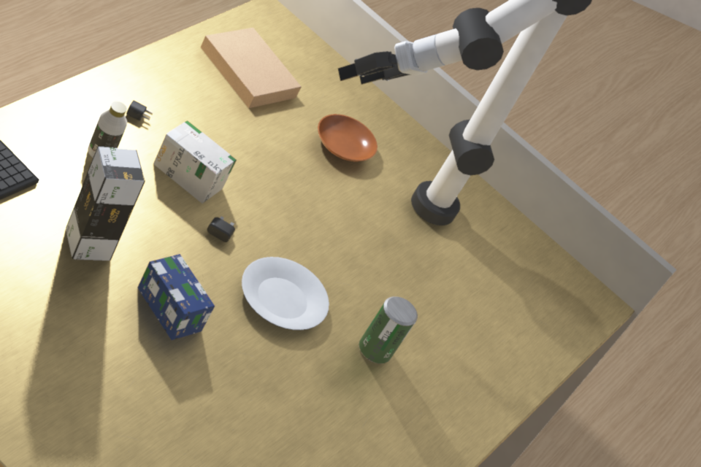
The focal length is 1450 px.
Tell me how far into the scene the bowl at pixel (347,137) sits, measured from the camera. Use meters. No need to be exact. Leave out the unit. 3
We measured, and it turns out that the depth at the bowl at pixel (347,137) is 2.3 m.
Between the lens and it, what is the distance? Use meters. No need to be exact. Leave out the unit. 2.3
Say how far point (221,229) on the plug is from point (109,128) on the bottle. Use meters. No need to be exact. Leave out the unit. 0.2
